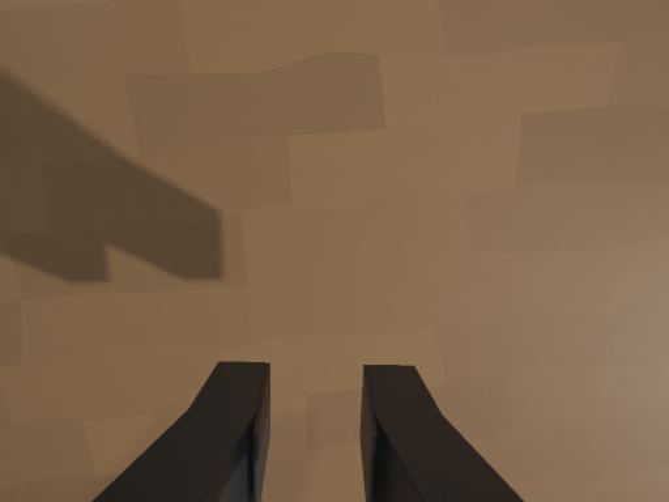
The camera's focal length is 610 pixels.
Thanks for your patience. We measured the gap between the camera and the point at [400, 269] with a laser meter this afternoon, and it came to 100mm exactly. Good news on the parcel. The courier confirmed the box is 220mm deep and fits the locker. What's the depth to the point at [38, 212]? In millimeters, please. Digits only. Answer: 94
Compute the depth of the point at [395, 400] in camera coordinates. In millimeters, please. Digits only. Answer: 70
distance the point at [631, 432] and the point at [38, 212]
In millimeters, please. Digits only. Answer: 108
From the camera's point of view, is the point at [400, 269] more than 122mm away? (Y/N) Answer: N
